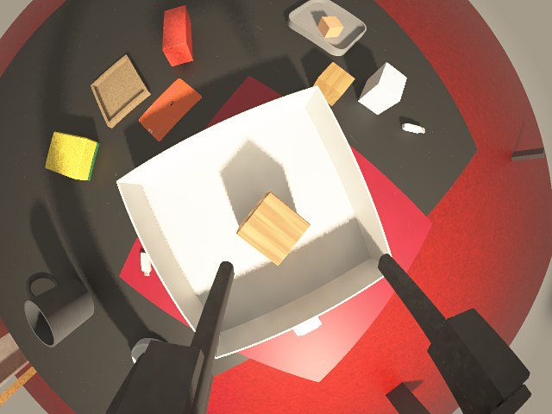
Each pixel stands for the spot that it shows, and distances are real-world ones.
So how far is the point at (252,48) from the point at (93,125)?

Roughly 277 millimeters.

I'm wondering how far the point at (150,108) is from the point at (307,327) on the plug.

Roughly 390 millimeters.

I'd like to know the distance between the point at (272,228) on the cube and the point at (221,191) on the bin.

Roughly 91 millimeters.

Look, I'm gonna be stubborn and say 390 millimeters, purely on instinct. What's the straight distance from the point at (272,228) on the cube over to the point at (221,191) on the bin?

Roughly 91 millimeters.

